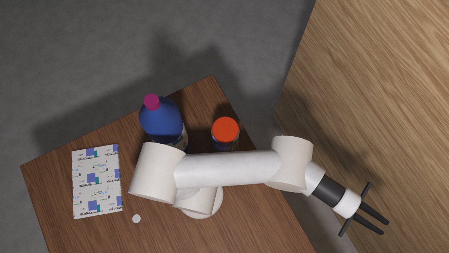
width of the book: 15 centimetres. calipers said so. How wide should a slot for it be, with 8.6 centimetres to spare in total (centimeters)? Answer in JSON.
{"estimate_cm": 23.6}

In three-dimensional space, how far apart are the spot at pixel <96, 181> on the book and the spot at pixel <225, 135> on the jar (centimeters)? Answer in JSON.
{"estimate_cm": 44.9}

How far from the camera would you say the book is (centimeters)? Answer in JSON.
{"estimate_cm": 103.6}

